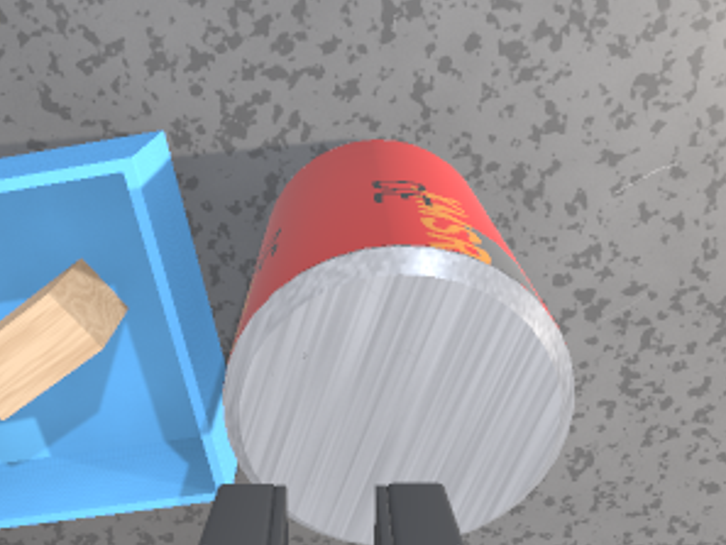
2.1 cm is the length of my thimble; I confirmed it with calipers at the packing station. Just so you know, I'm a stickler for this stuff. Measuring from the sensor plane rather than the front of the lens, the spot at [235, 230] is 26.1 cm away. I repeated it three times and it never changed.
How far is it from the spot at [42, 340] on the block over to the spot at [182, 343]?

4.8 cm

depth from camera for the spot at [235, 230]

26.1 cm

